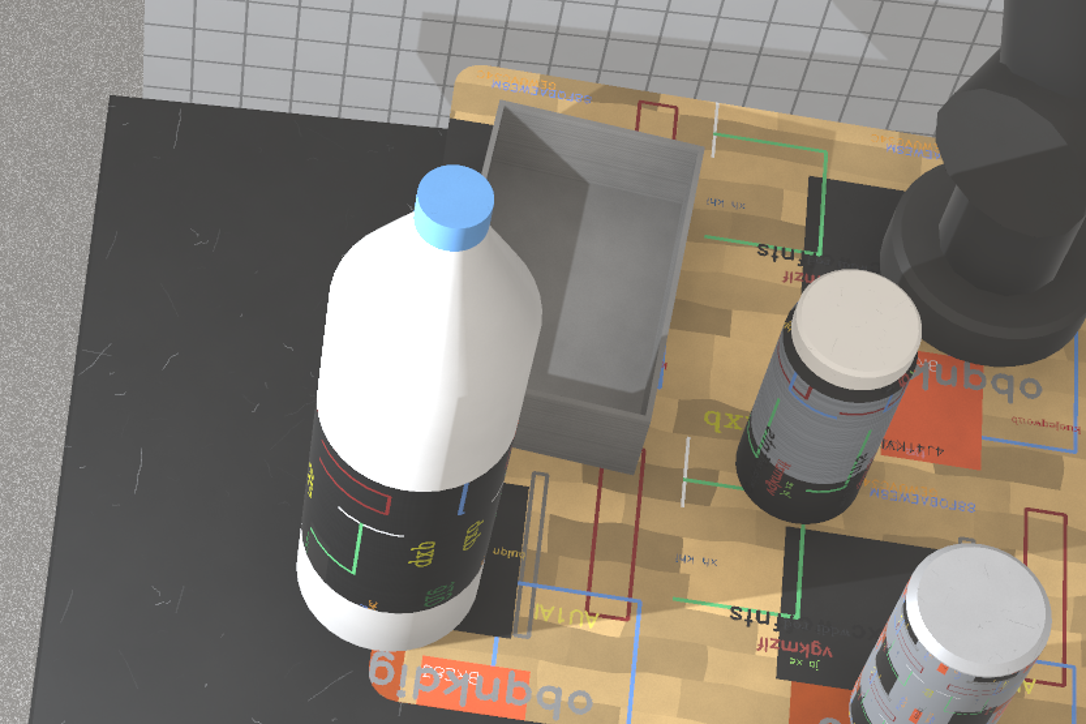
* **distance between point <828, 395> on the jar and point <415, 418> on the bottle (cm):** 23
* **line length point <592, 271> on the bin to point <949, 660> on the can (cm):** 32
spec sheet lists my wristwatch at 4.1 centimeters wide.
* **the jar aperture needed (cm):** 6
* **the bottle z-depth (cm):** 117
